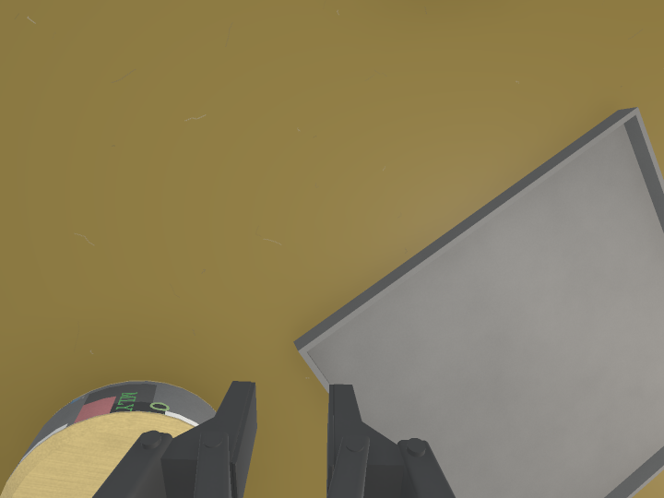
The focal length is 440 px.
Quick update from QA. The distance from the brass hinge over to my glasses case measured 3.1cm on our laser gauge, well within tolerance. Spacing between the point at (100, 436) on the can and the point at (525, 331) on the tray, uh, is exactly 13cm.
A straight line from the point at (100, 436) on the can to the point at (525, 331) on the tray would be 13cm long.
